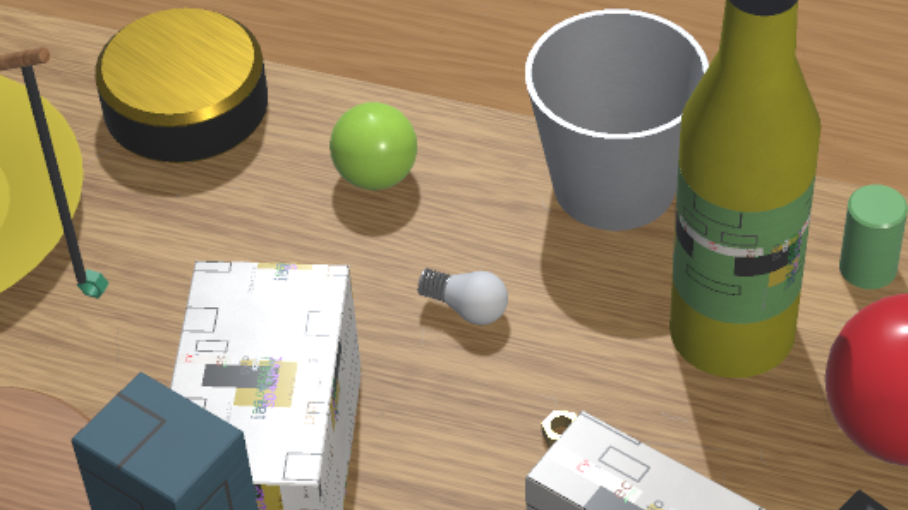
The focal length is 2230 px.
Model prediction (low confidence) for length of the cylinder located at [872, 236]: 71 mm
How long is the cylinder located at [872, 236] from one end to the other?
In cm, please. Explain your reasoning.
Depth ≈ 106.3 cm
Edge pixels: (864, 286), (881, 186)
Span in pixels = √((881 - 864)² + (286 - 186)²) = 101 px
True span = depth × span in pixels / focal length = 106.3 × 101 / 2230 = 4.8 cm
